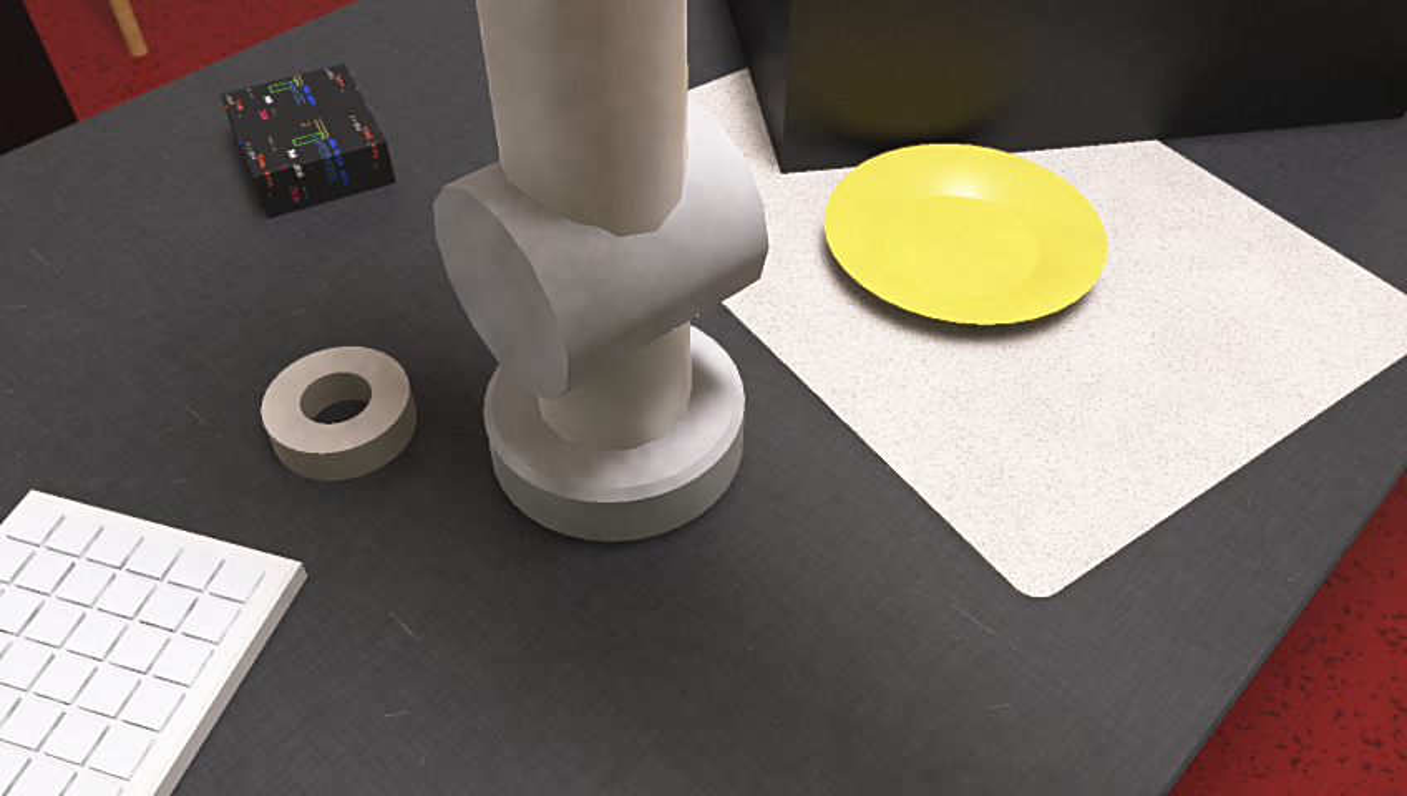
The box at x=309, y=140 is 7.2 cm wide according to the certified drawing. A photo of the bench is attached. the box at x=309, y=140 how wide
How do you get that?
Real size: about 7.2 cm (given)
There's nothing to calculate: the width is 7.2 cm.
